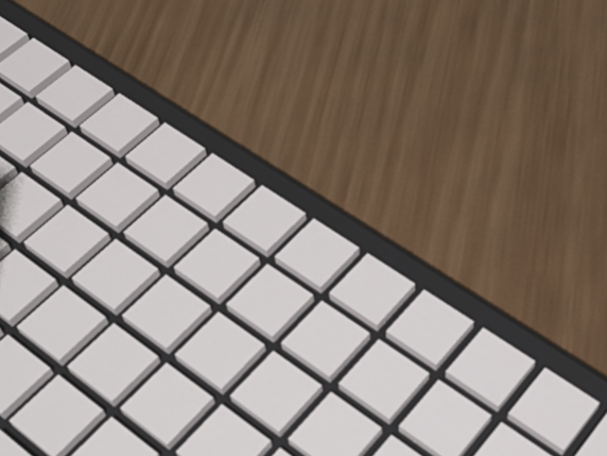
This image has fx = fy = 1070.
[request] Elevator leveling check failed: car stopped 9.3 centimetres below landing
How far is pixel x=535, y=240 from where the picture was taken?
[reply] roughly 30.4 centimetres
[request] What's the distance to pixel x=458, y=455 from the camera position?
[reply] roughly 24.9 centimetres
